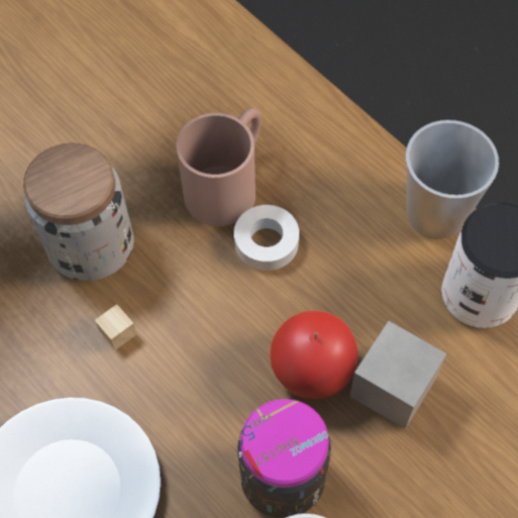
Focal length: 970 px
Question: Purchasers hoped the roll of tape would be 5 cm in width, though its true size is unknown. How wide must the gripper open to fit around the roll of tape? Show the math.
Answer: Distance ≈ 92.4 cm
Endpoints: (234, 237), (298, 237)
Span in the image = 298 - 234 = 64 px
Physical span = distance · span in the image / focal length = 92.4 · 64 / 970 = 6.1 cm
